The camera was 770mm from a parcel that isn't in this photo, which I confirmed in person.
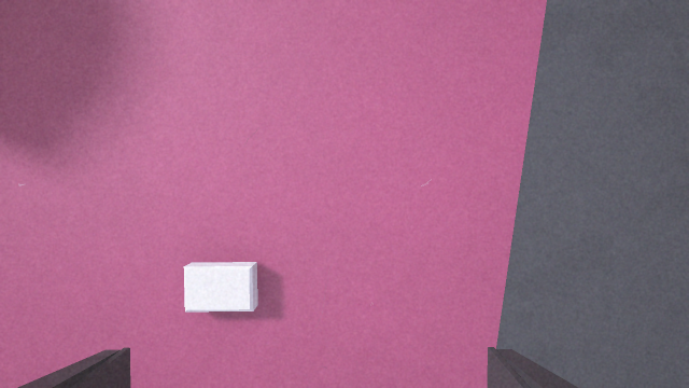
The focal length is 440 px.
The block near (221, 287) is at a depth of 169mm.
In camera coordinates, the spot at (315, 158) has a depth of 177mm.
